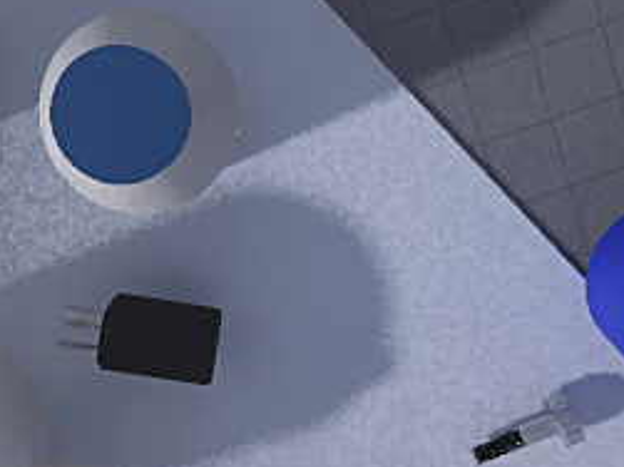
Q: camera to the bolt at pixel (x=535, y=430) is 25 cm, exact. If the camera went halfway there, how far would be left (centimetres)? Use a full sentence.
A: Going by the figure you gave, it's 12.5 centimetres.
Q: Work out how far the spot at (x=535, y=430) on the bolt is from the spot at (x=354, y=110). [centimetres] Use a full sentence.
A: The direct distance between the spot at (x=535, y=430) on the bolt and the spot at (x=354, y=110) works out to 10.5 centimetres.
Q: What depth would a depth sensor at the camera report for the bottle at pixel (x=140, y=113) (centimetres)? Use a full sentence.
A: In camera coordinates, the bottle at pixel (x=140, y=113) has a depth of 15 centimetres.
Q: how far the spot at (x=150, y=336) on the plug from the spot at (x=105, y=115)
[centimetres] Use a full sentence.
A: From the spot at (x=150, y=336) on the plug to the spot at (x=105, y=115) it is 8.4 centimetres.
